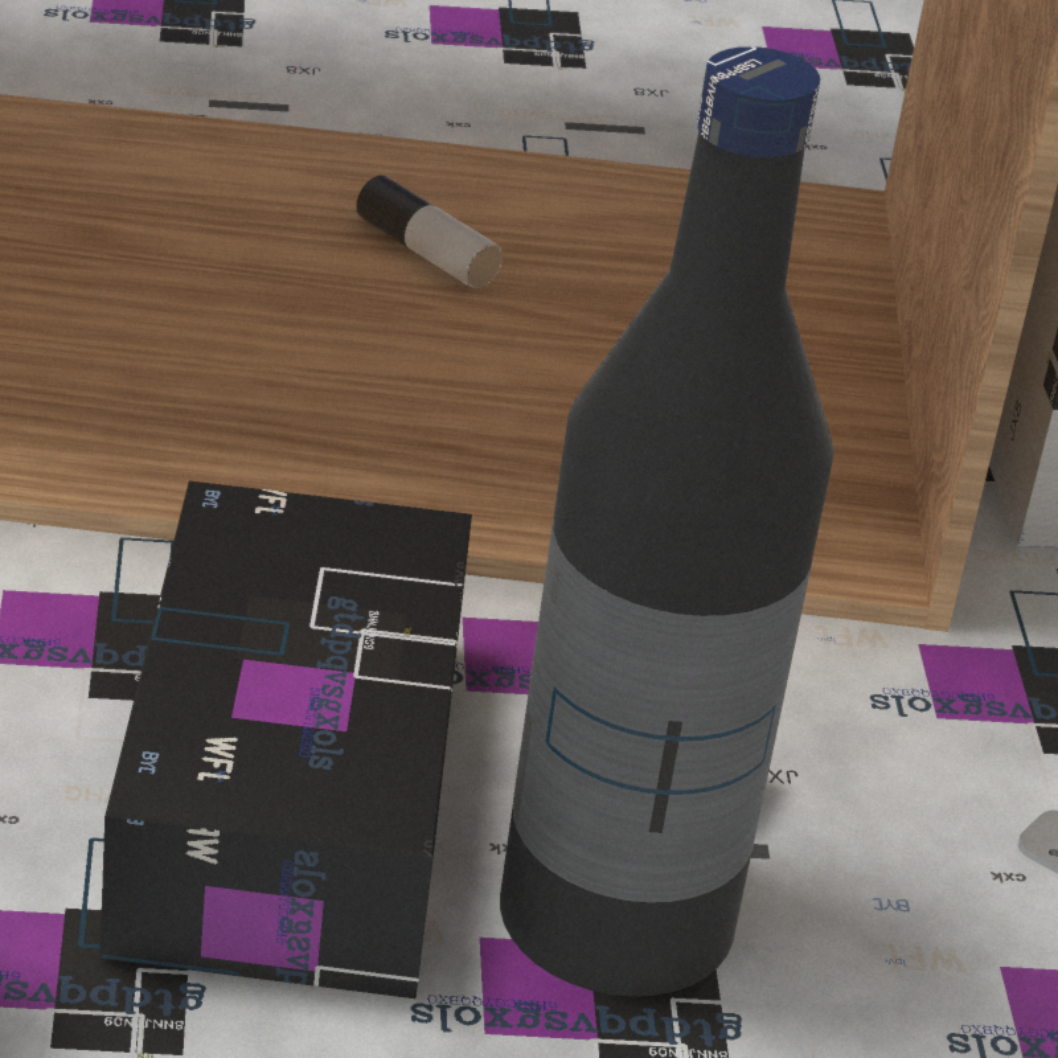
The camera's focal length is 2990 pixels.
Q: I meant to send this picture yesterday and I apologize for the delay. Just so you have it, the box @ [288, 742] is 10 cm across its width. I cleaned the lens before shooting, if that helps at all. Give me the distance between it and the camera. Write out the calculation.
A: Real size = 10.0 cm (as stated)
Endpoints: (129, 719), (443, 756)
Size in the image = sqrt((443 - 129)^2 + (756 - 719)^2) = 316 px
Depth = focal length * real size / size in the image = 2990 * 10.0 / 316 = 94.6 cm
